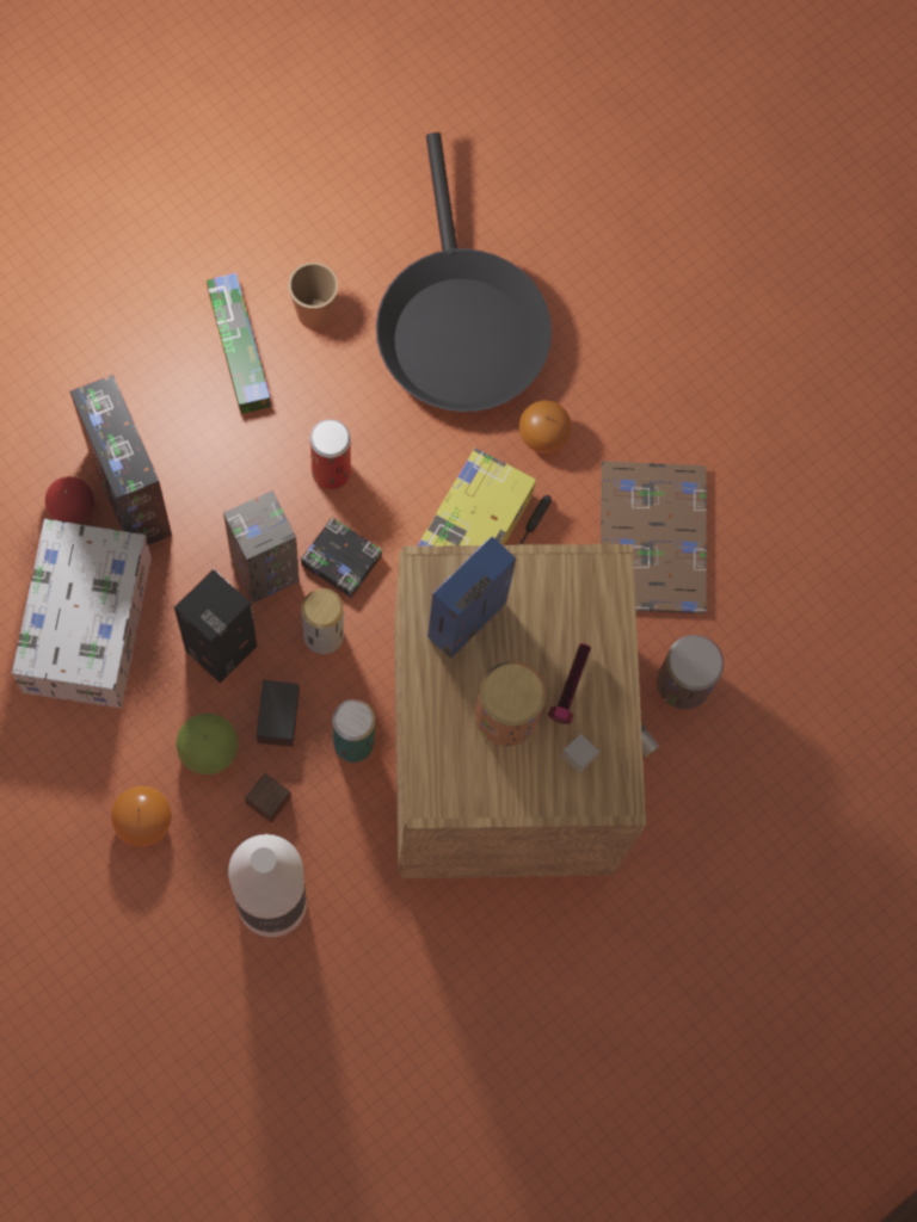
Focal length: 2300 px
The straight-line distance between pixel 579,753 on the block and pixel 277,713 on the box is 50 cm.
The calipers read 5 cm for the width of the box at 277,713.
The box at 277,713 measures 5 cm across.
